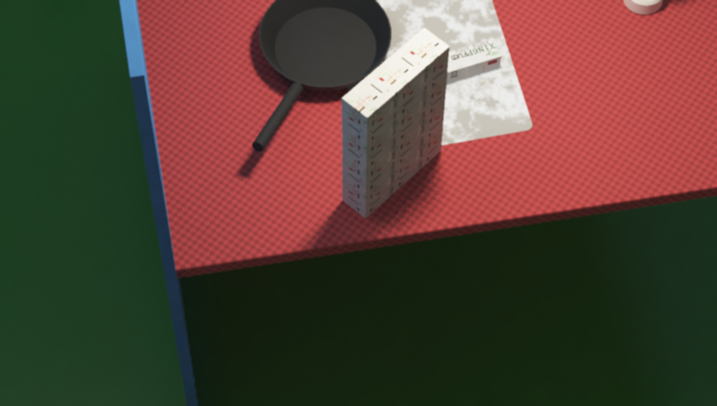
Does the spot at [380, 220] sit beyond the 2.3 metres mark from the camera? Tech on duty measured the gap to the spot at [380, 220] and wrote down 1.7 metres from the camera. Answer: no
